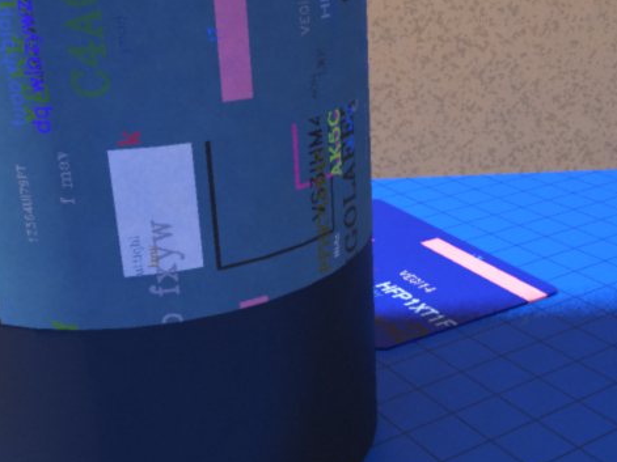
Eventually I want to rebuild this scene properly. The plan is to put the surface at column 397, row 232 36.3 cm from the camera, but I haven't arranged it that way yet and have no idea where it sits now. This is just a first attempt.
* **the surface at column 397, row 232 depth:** 26.3 cm
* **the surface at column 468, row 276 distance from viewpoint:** 23.1 cm
